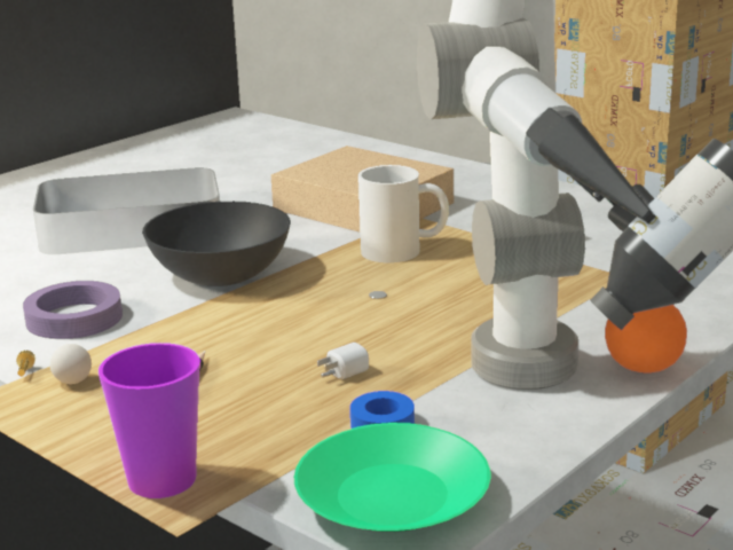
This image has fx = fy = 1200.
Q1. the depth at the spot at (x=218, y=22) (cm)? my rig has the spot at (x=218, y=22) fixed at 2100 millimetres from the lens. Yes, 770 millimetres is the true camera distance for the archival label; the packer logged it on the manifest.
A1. 210

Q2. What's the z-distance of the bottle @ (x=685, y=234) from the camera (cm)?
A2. 78.9

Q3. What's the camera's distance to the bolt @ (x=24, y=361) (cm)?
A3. 123.2

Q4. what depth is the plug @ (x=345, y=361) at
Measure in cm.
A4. 118.8

